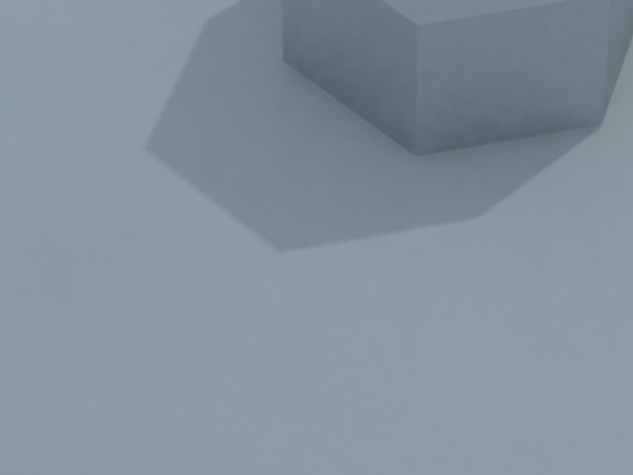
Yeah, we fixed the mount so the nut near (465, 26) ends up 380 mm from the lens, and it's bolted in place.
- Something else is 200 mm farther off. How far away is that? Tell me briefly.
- That would be 580 mm.
